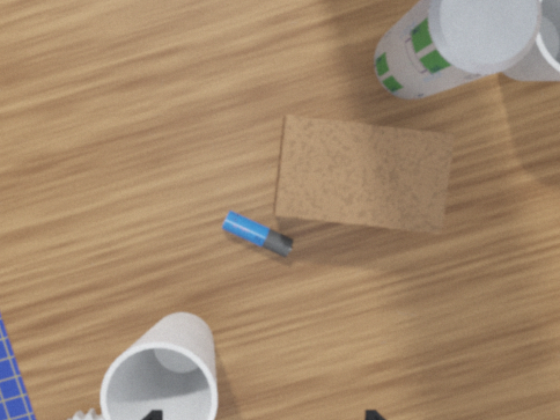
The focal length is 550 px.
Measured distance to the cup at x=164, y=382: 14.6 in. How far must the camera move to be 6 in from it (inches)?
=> 8.6 in.
